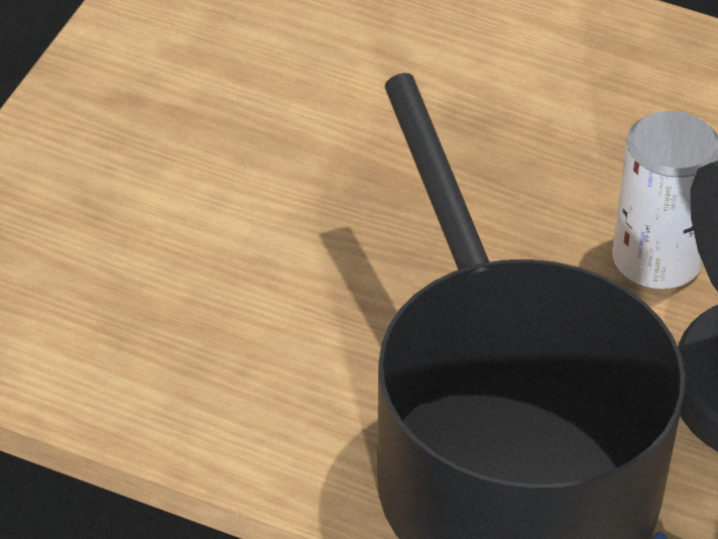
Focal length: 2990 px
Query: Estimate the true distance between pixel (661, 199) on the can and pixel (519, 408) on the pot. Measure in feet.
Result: 0.6
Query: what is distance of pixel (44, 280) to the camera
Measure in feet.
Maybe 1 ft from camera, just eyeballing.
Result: 7.1
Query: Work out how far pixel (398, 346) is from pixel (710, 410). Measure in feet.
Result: 0.7
